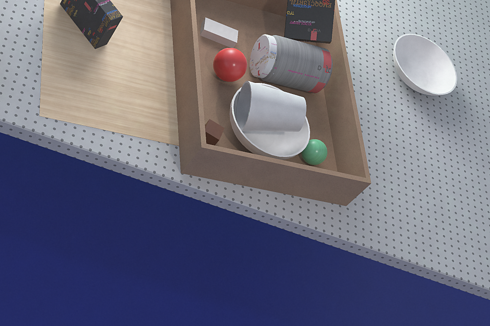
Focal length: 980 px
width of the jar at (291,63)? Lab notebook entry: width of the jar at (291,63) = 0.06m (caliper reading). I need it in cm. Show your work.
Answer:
Real span = 6.0 cm (your figure)
So the width is 6.0 cm.
